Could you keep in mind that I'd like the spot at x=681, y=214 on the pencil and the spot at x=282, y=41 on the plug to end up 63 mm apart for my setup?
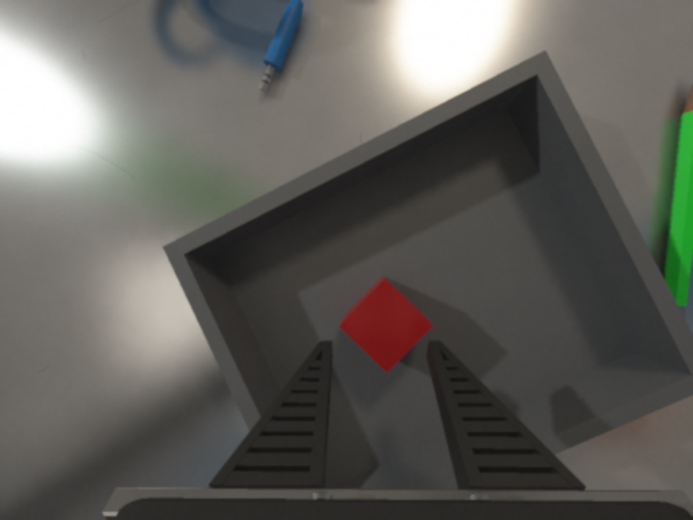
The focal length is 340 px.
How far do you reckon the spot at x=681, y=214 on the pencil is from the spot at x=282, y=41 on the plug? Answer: 214 mm
